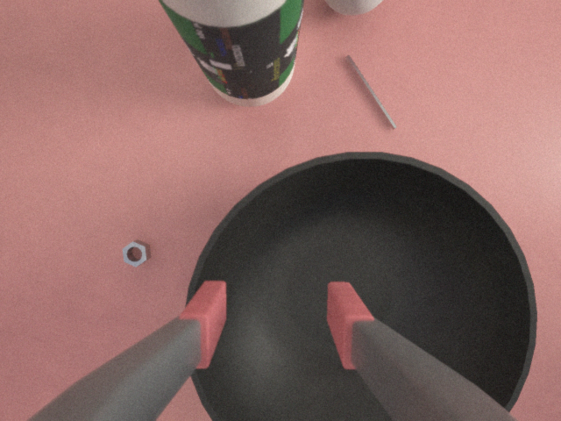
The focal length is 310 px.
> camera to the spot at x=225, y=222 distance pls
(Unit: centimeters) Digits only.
12.9
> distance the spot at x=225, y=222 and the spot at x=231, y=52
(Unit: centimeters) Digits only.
6.4
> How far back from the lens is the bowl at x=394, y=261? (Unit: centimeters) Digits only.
17.8
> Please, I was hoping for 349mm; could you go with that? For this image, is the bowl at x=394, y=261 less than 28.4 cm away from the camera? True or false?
True.
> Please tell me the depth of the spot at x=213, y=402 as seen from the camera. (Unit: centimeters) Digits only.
13.7
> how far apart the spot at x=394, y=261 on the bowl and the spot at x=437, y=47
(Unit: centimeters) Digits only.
12.5
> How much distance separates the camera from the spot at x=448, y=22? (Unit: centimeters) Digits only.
17.4
